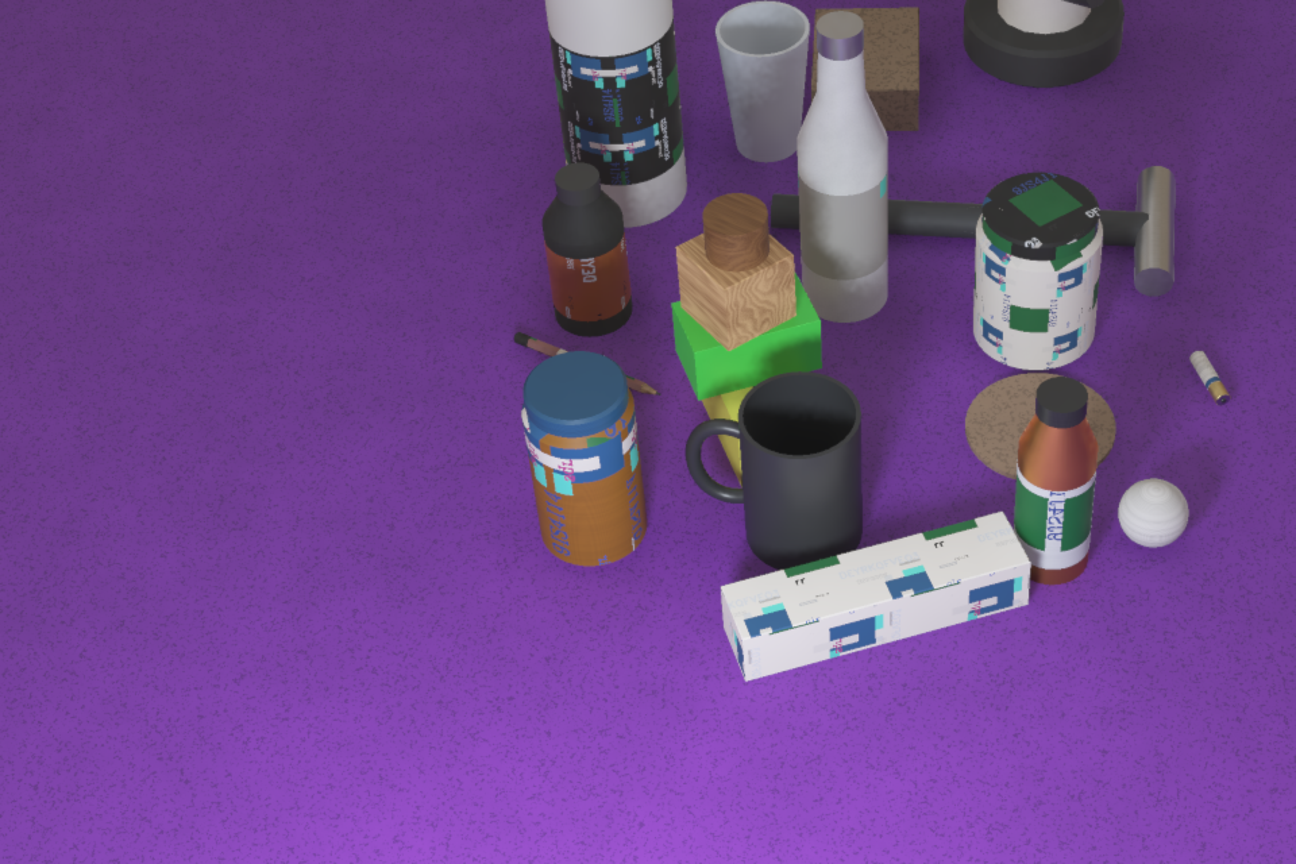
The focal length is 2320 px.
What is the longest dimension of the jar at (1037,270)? 0.13 meters
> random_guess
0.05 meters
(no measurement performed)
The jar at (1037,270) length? 0.13 meters
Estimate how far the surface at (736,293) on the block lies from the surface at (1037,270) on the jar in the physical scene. 0.21 meters
